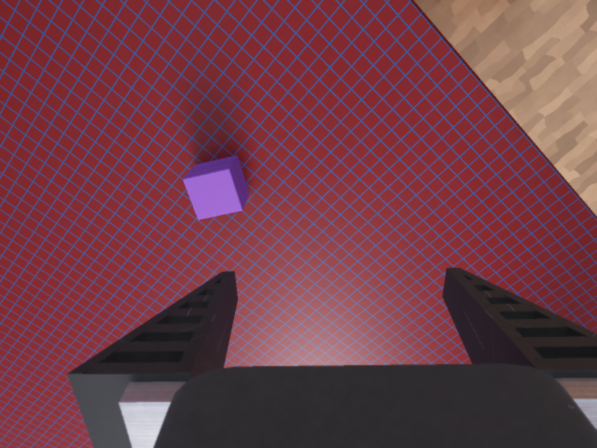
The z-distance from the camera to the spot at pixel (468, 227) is 0.27 meters.
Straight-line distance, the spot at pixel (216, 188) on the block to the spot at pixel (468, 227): 0.174 meters.
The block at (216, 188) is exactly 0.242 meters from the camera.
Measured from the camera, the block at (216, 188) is 0.242 meters away.
